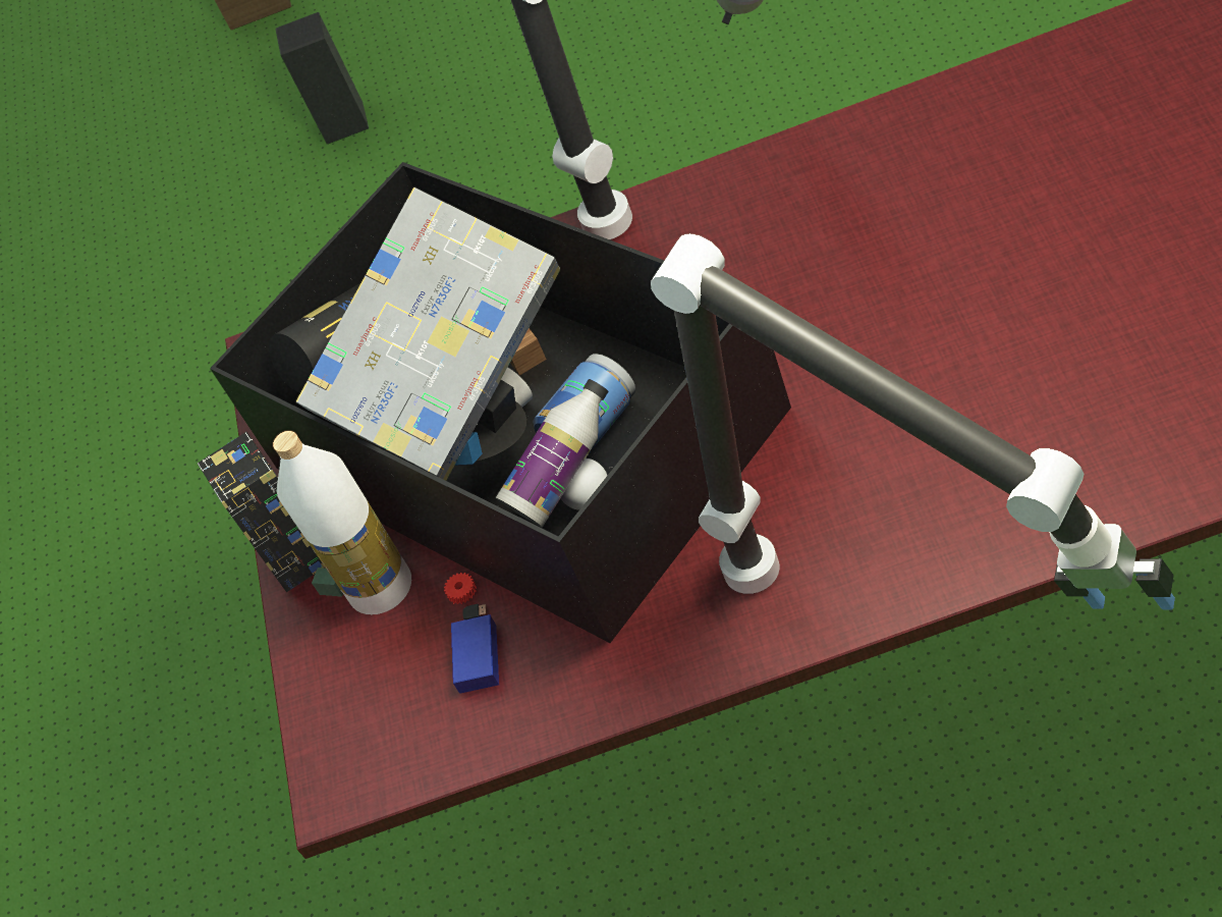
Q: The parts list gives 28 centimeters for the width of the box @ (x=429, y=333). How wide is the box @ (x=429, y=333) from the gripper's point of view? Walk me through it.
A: Actual size: about 28.0 cm (as stated)
No estimate is needed, so the answer is 28.0 cm.
